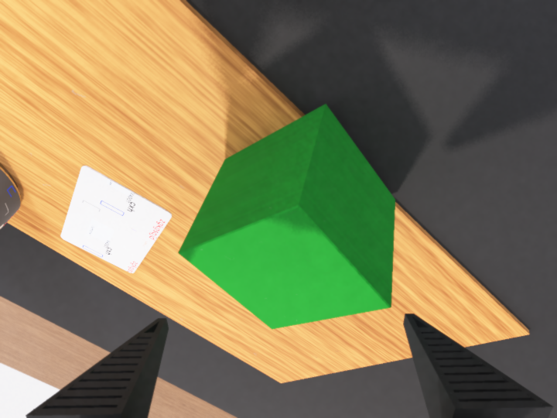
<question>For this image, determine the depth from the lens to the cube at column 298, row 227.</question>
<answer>0.125 m</answer>
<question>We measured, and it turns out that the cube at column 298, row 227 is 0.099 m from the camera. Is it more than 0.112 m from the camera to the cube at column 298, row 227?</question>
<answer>no</answer>
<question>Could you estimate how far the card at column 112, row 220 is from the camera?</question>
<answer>0.195 m</answer>
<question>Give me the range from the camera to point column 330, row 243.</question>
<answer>0.101 m</answer>
